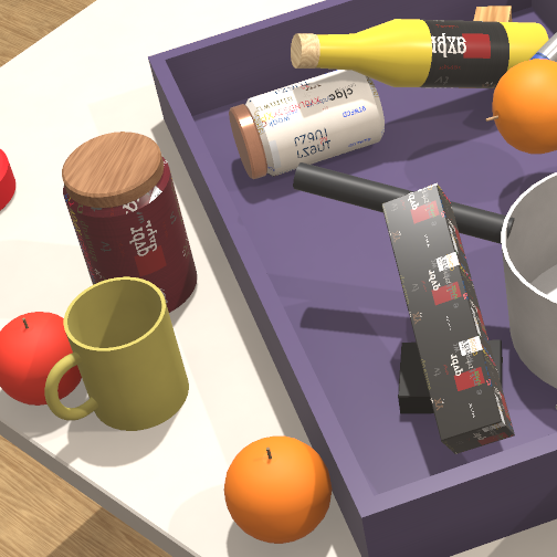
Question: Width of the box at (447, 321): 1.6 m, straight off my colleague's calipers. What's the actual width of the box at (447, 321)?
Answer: 1.6 m can't be right. It looks like about 0.05 m.

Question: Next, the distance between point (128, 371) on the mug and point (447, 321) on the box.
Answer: 0.245 m

